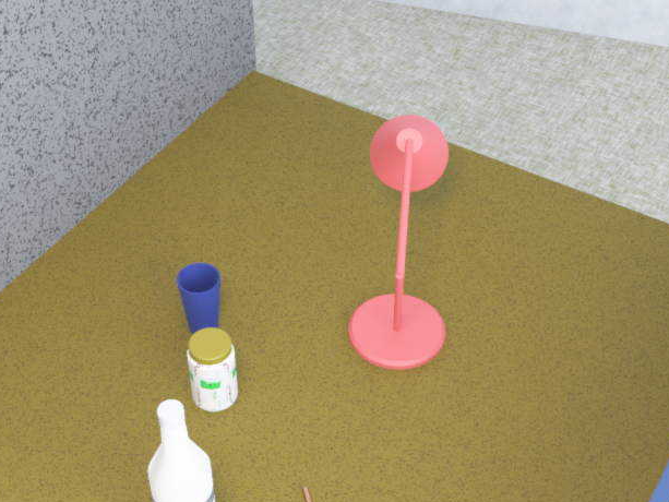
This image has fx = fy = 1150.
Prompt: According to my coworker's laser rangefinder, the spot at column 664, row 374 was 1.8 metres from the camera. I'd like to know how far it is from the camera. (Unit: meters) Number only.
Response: 1.8

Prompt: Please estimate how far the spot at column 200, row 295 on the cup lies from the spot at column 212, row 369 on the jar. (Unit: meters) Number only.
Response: 0.15

